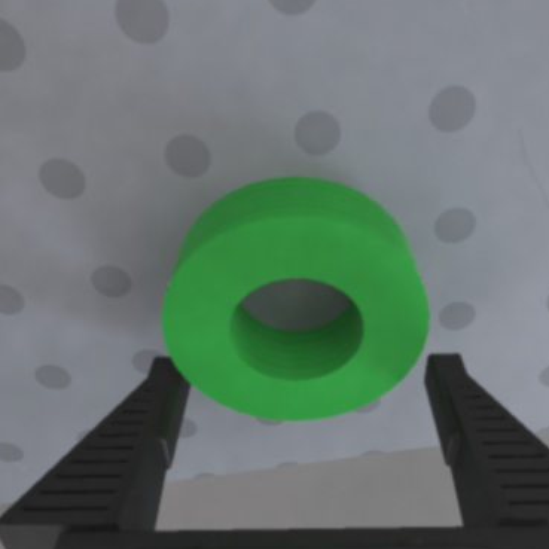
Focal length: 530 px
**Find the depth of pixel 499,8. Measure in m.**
0.101

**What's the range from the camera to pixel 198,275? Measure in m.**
0.117

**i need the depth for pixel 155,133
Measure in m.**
0.118

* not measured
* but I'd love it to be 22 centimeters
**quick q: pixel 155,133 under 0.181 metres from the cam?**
Yep.

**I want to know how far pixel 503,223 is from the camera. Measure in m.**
0.129

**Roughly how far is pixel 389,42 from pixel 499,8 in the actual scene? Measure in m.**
0.022

